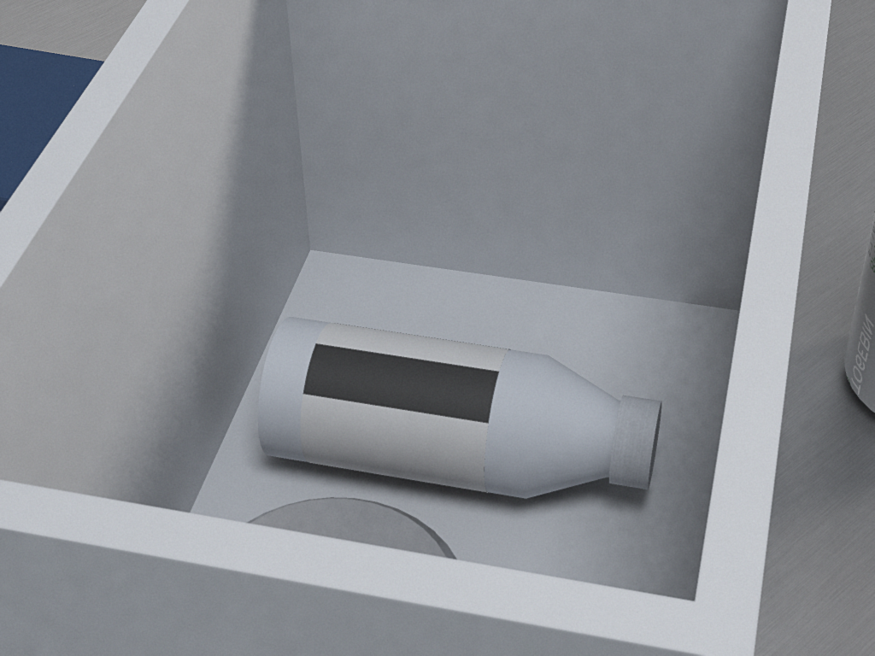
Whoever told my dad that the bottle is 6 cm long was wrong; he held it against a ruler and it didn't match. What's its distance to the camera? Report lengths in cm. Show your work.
True size ≈ 13.3 cm
Edges: (260, 382), (656, 445)
Apparent size = √((656 − 260)² + (445 − 382)²) = 401 px
Focal length ≈ 1630 px
Distance = focal length × true size / apparent size = 1630 × 13.3 / 401 = 54.1 cm
